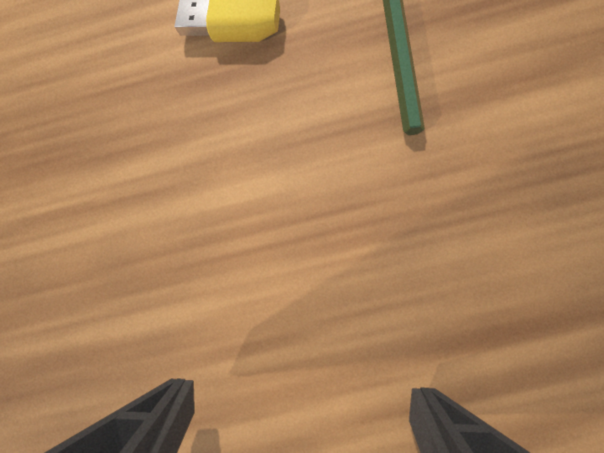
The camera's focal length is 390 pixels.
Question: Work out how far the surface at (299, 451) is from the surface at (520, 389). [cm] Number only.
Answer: 5.8

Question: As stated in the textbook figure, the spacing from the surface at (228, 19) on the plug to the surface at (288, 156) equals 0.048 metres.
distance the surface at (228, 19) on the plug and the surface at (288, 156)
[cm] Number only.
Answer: 4.8

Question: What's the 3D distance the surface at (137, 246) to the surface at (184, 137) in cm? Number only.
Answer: 3.7

